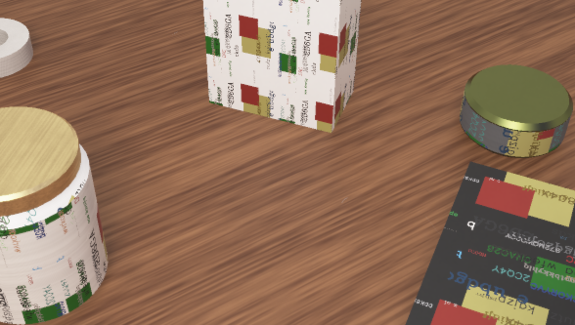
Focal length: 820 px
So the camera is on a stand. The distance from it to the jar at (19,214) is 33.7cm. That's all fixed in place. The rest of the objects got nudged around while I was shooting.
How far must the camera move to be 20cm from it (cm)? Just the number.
13.7

